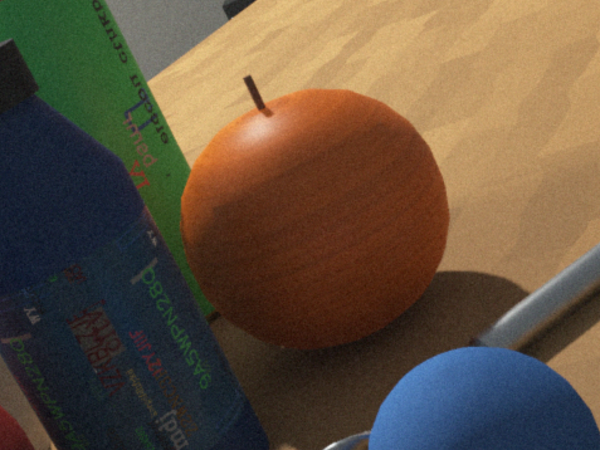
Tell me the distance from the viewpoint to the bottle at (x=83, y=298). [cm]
The distance from the camera to the bottle at (x=83, y=298) is 25.3 centimeters.
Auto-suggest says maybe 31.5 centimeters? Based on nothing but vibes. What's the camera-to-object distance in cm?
The camera depth at the bottle at (x=83, y=298) is 25.3 centimeters.
